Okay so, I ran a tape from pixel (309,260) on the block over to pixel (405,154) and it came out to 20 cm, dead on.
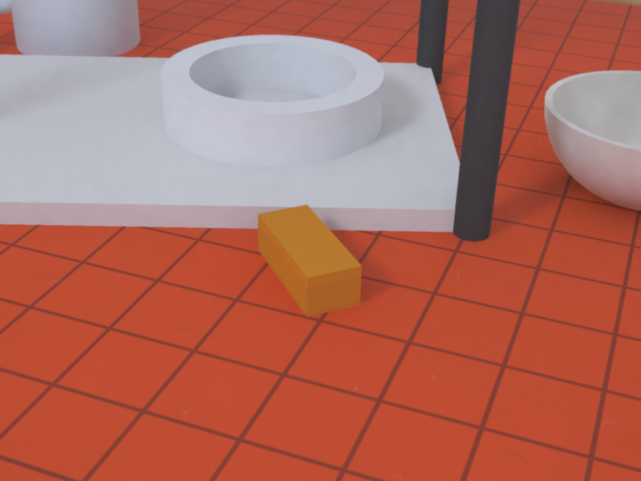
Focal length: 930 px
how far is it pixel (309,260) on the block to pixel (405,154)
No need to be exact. 20 cm
